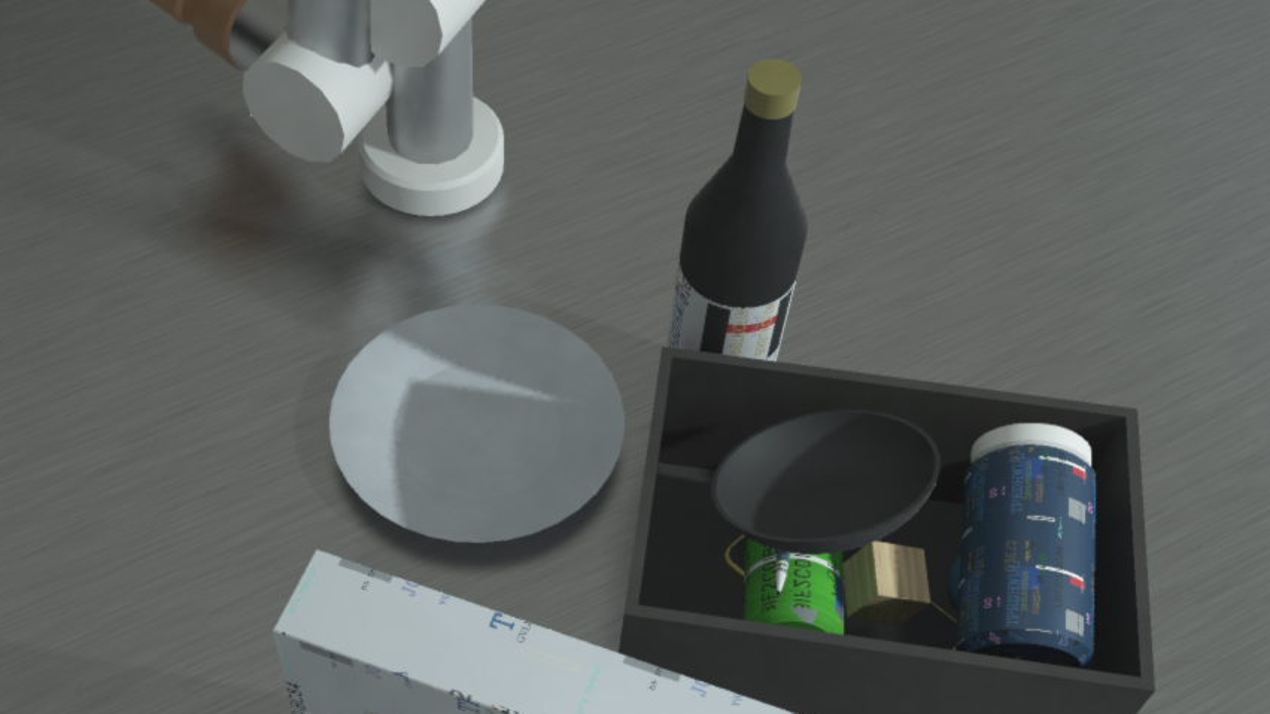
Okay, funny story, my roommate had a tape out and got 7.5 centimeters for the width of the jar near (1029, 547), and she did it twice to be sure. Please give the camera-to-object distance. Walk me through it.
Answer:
Real size ≈ 7.5 cm, as given
Opposite edges: (961, 540), (1093, 547)
Size in the image = √((1093 − 961)² + (547 − 540)²) = 132 px
Focal length ≈ 1550 px
Depth = focal length × real size / size in the image = 1550 × 7.5 / 132 = 88.1 cm
